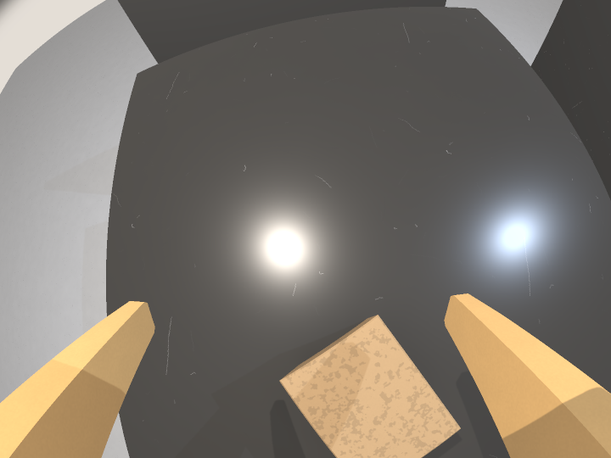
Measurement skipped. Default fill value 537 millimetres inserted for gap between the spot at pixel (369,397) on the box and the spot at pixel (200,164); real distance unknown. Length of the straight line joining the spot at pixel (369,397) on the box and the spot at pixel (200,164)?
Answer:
229 millimetres
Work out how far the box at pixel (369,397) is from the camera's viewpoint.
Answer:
117 millimetres
